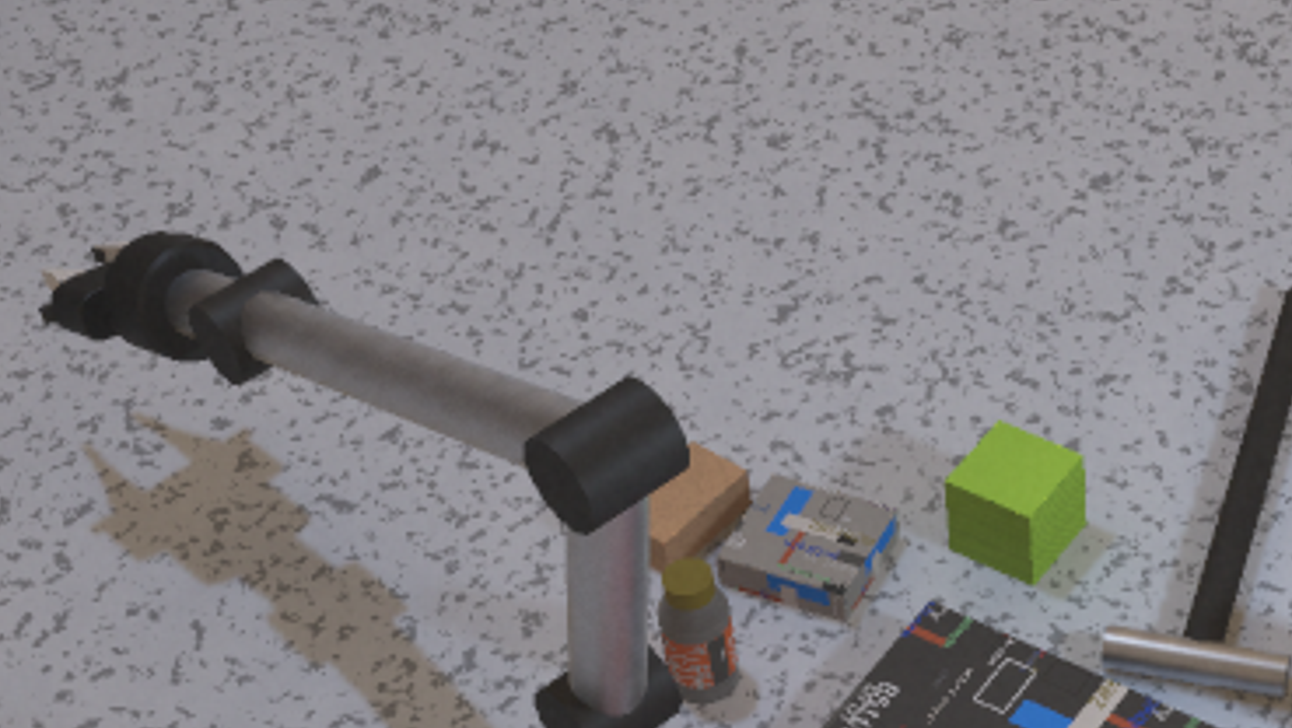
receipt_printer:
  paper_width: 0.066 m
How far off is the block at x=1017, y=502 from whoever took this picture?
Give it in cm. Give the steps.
Actual size ≈ 9.2 cm
Edges: (949, 472), (1080, 531)
Apparent size = sqrt((1080 - 949)^2 + (531 - 472)^2) = 144 px
Focal length ≈ 2980 px
Distance from the camera = focal length * actual size / apparent size = 2980 * 9.2 / 144 = 190.4 cm
